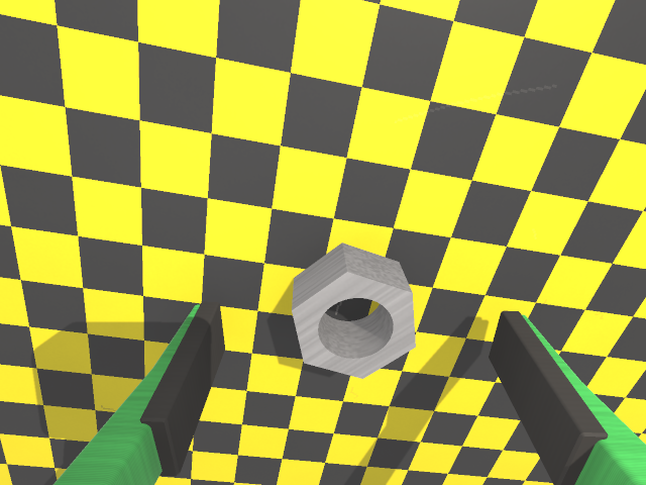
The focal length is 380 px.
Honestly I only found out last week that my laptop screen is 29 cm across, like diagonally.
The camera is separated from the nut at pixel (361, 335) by 11.7 cm.
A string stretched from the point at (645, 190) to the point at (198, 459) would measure 17.8 cm.
